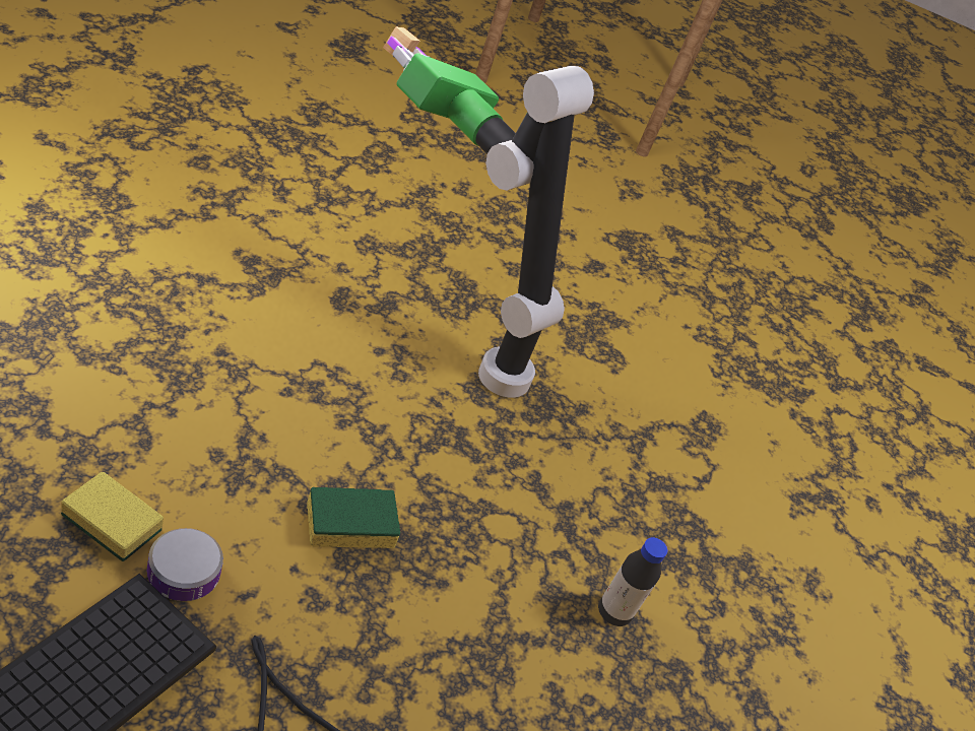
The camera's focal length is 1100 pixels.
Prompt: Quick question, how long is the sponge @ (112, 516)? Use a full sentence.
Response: The span of the sponge @ (112, 516) along its longest direction is 0.11 m.

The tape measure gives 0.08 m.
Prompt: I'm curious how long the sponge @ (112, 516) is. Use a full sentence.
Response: The span of the sponge @ (112, 516) along its longest direction is 0.08 m.

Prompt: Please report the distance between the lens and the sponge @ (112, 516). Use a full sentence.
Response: The depth of the sponge @ (112, 516) is 0.98 m.

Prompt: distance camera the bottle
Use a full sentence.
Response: The bottle is at a depth of 1.03 m.

